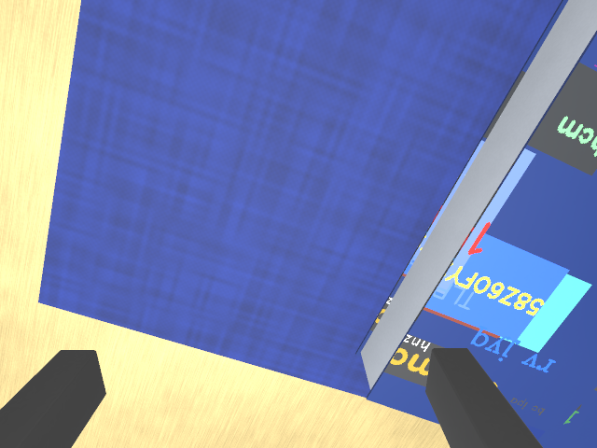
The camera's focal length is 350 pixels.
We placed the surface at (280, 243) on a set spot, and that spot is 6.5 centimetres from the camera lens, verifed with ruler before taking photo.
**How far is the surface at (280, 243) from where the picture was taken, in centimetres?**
6.5 centimetres

